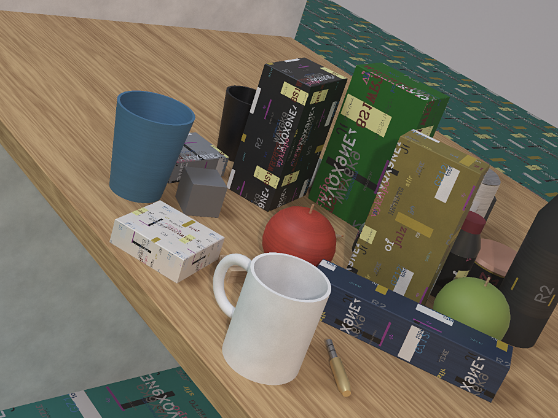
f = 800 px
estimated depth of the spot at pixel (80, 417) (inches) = 72.3
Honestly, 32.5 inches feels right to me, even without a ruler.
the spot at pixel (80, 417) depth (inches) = 72.3
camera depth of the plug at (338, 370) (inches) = 27.6
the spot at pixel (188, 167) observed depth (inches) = 35.3
